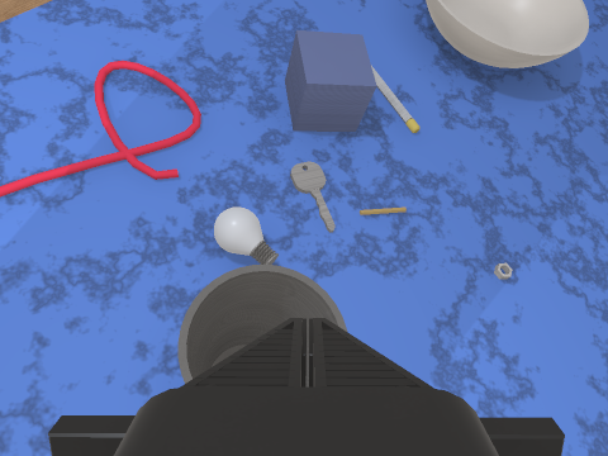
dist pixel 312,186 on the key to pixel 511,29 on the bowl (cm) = 27
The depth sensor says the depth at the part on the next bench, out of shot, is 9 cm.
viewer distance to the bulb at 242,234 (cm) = 27
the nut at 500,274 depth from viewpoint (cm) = 32
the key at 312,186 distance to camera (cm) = 32
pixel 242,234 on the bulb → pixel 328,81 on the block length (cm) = 12
